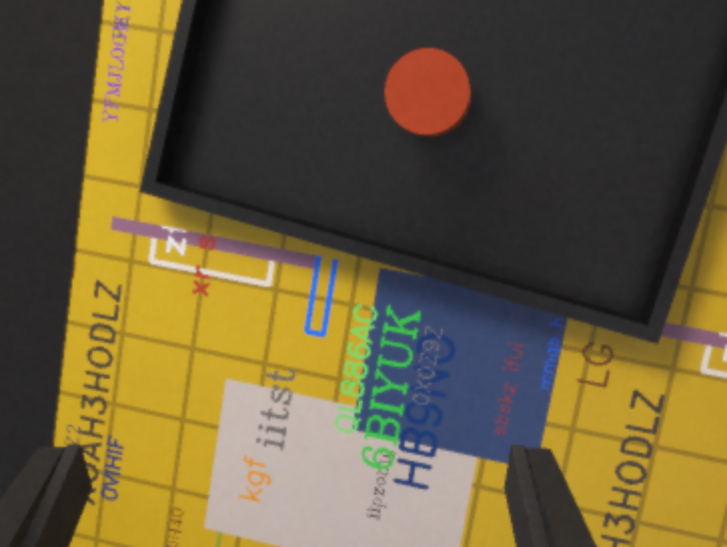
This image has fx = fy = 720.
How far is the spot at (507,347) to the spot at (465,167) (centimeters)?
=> Approximately 10.6 centimetres
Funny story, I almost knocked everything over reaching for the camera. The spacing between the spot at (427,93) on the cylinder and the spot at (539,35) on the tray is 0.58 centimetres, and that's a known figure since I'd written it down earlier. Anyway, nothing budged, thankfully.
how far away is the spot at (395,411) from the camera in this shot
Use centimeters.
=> Approximately 43.2 centimetres
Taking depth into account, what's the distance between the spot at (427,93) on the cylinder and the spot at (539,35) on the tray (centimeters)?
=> About 7.6 centimetres, going by the photo. Is 0.58 centimetres a typo?
